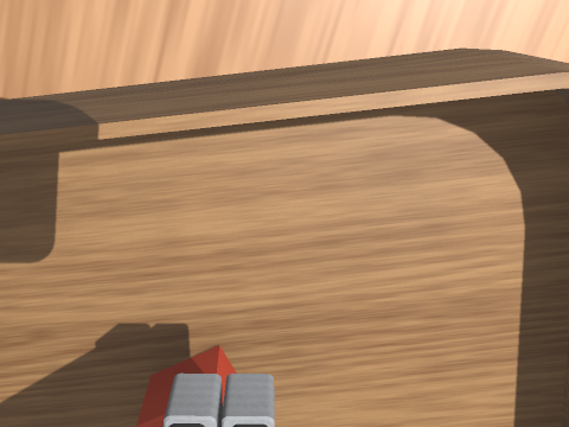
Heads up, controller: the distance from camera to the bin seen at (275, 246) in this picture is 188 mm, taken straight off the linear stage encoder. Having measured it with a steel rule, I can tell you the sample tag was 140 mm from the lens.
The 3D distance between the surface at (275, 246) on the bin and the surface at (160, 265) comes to 39 mm.
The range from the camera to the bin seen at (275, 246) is 188 mm.
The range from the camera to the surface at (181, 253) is 187 mm.
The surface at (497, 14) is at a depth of 169 mm.
